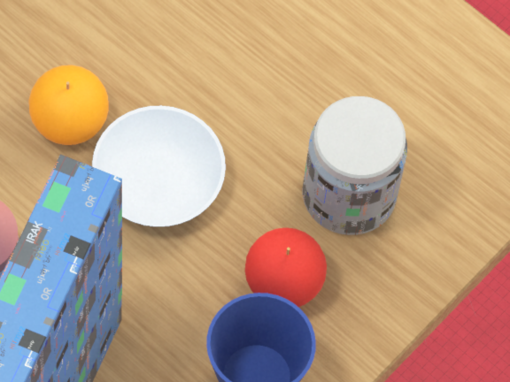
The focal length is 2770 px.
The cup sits 2.26 m from the camera.
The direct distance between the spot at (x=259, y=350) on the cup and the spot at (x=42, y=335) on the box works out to 0.34 m.
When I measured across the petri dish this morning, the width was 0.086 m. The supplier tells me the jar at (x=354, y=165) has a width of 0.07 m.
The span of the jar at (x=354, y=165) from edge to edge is 0.07 m.
